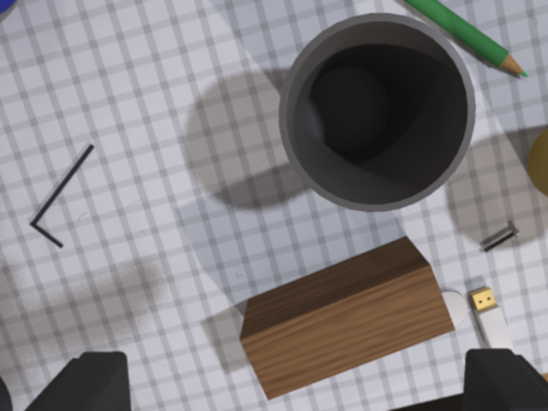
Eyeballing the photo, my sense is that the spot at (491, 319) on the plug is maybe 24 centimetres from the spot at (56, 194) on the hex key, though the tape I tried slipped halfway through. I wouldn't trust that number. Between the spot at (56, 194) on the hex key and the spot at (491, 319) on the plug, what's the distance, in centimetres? 27.2 centimetres
